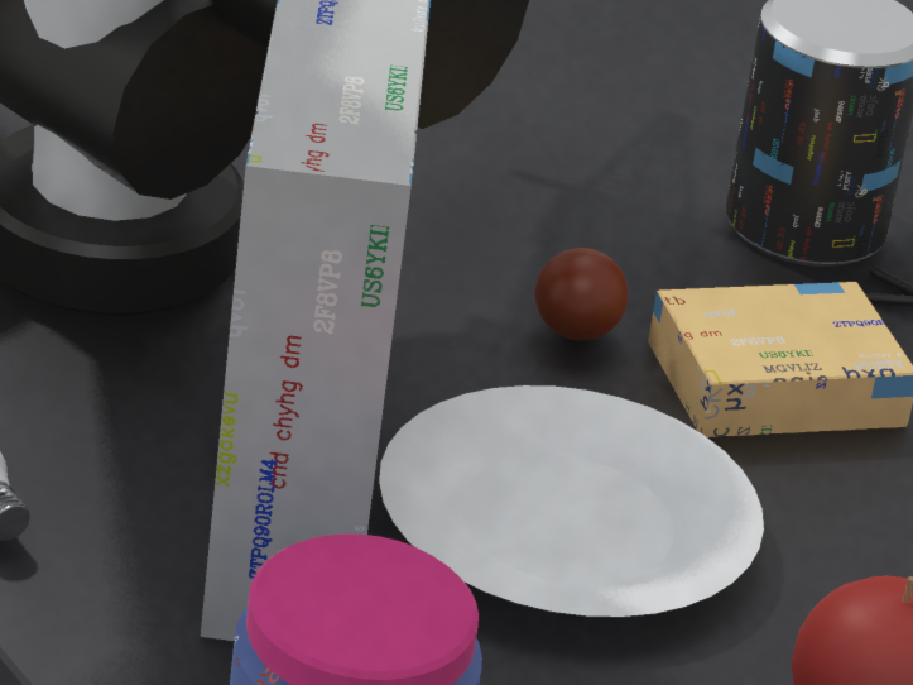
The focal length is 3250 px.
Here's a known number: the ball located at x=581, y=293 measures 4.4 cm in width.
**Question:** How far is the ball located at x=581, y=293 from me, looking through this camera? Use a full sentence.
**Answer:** The camera sees the ball located at x=581, y=293 at a depth of 157.9 cm.

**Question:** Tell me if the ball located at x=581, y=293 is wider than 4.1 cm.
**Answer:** Yes

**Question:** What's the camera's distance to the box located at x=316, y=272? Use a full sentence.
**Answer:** The camera is separated from the box located at x=316, y=272 by 129 cm.

